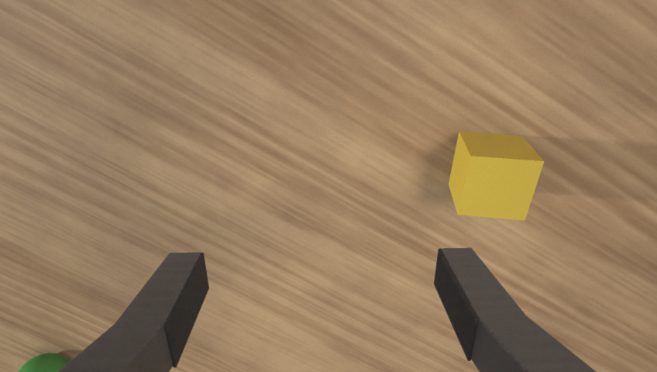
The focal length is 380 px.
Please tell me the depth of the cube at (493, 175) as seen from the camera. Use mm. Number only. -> 179
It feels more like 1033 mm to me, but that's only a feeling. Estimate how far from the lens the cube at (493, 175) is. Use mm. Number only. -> 179
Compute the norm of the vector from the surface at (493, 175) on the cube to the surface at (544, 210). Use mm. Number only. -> 65
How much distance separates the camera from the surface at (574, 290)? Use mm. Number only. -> 244
